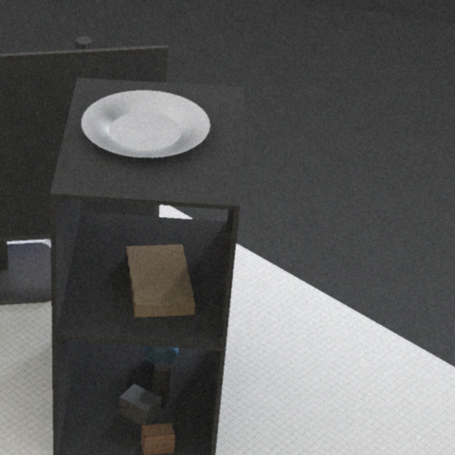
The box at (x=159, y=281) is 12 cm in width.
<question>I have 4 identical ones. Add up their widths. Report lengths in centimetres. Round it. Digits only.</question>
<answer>48</answer>
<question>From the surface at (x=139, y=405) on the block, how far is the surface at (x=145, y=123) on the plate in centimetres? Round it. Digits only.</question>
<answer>63</answer>
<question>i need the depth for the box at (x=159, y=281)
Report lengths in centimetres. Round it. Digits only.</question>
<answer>264</answer>
